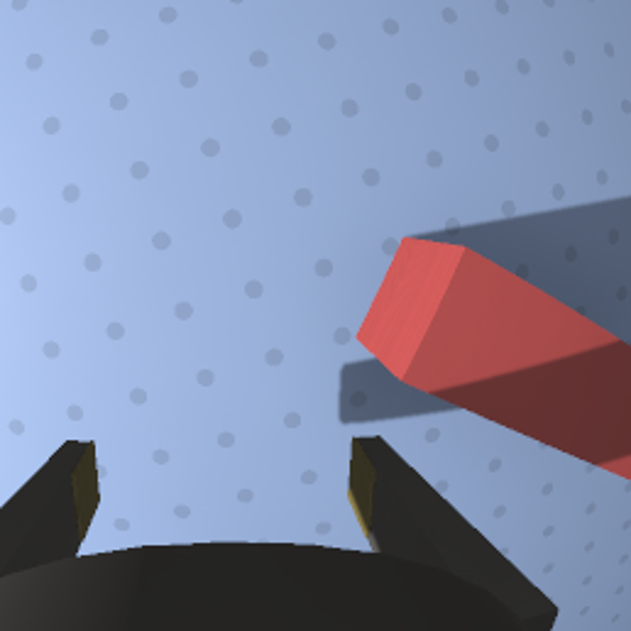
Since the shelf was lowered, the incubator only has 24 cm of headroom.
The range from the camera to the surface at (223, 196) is 16 cm.
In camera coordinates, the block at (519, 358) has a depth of 13 cm.
